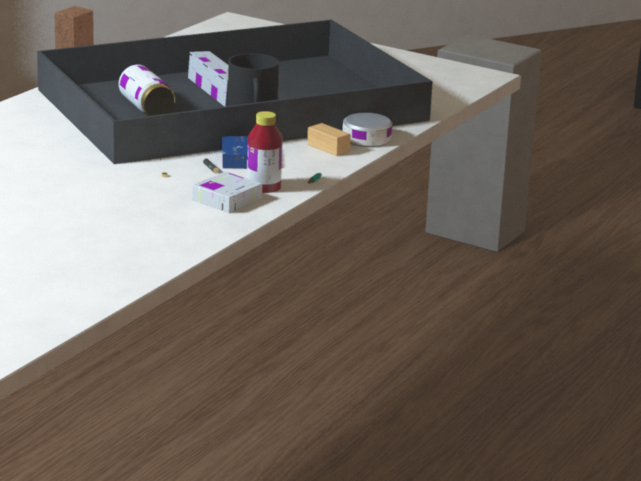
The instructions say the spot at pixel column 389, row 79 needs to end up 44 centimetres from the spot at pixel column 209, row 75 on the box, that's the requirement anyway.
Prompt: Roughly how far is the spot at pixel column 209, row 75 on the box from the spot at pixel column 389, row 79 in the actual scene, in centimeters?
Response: 33

